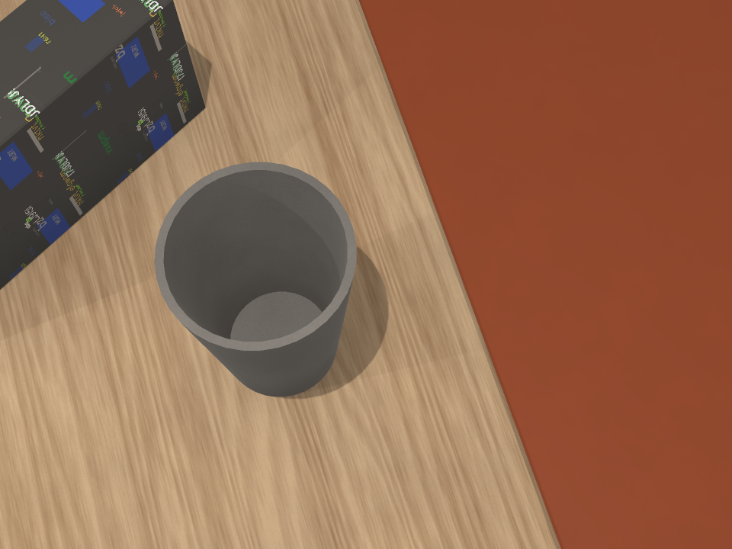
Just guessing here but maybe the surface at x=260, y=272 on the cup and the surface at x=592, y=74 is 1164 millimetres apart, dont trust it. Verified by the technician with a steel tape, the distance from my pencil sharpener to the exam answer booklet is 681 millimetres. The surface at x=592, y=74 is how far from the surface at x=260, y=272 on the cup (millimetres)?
About 1185 millimetres

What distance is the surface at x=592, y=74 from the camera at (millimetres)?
About 1562 millimetres

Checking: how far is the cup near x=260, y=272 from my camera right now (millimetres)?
About 460 millimetres

